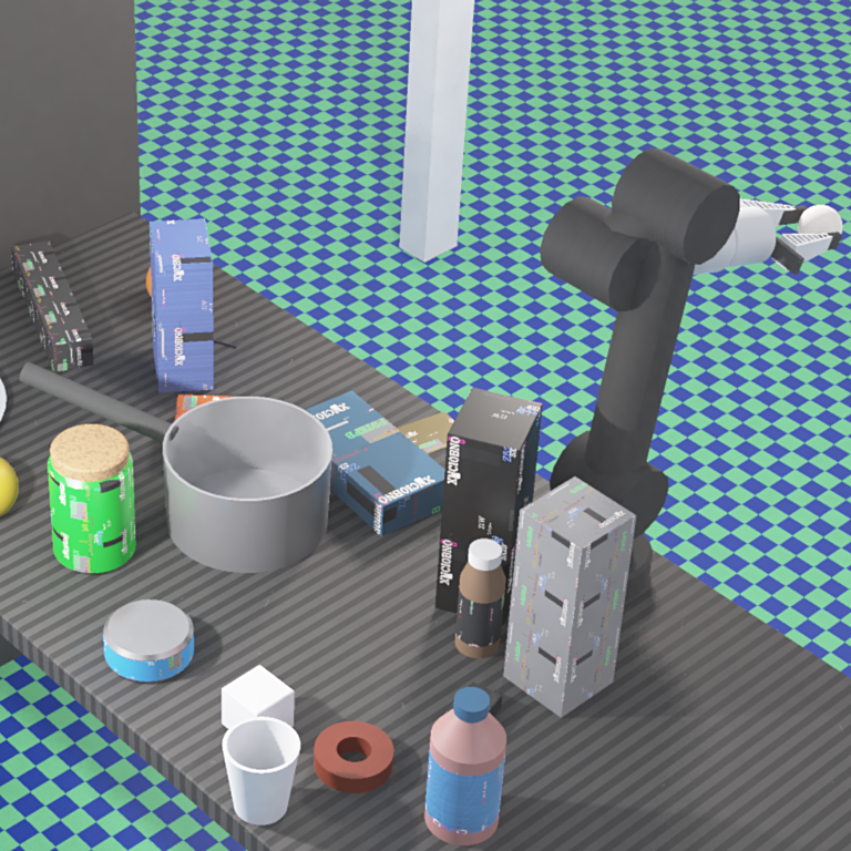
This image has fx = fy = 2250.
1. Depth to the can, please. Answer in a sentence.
It's about 2.11 meters away.
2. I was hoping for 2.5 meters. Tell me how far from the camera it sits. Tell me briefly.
2.11 meters, roughly.
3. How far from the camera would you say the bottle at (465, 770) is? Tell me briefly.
Close to 1.91 meters.
